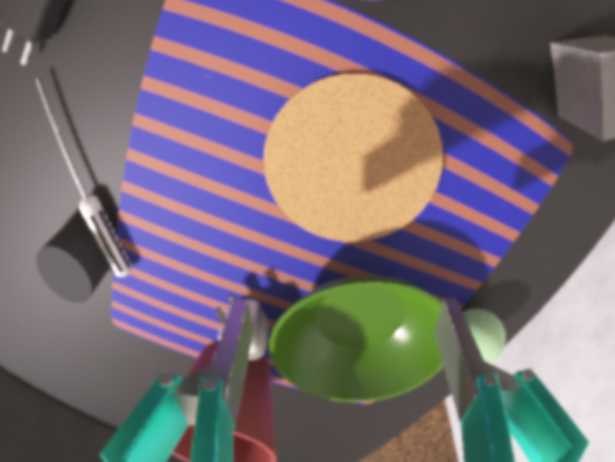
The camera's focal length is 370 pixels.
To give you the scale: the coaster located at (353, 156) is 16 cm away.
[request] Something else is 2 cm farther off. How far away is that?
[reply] 18 cm
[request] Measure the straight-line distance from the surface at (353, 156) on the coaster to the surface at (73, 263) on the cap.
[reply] 16 cm
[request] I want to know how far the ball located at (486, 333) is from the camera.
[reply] 18.3 cm
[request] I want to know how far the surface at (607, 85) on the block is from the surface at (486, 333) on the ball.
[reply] 14.2 cm
